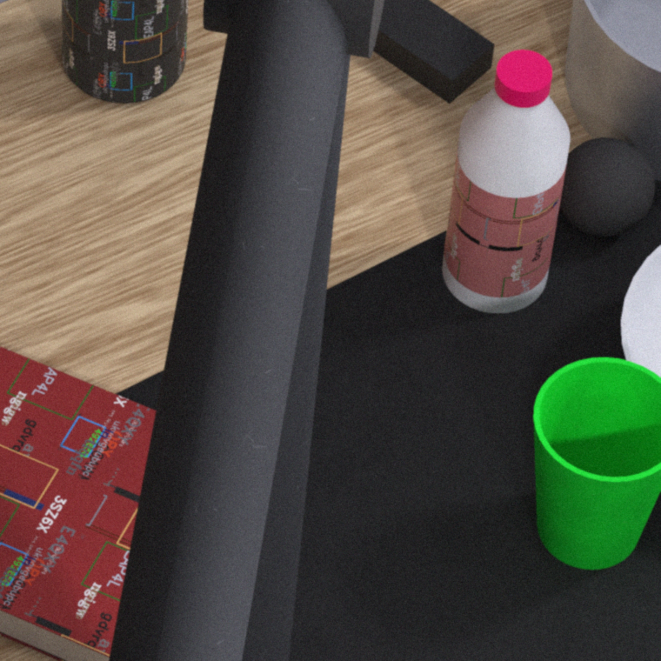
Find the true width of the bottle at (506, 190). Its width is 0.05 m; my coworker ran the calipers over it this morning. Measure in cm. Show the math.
Real span ≈ 5.0 cm (as stated)
No estimate is needed, so the answer is 5.0 cm.
